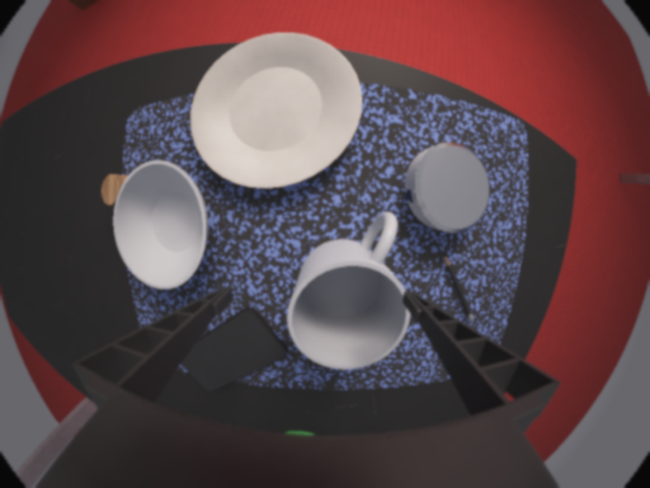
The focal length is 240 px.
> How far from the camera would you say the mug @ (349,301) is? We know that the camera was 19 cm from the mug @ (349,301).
19 cm.
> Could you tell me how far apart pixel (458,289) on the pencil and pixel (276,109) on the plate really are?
21.3 cm.
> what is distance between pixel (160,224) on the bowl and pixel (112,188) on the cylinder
5.8 cm.
